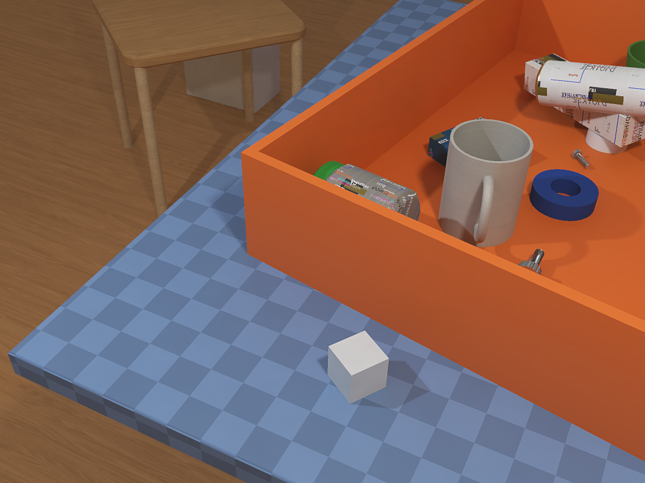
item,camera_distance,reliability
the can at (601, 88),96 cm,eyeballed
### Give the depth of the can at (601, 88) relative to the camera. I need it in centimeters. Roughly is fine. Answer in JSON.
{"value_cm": 83}

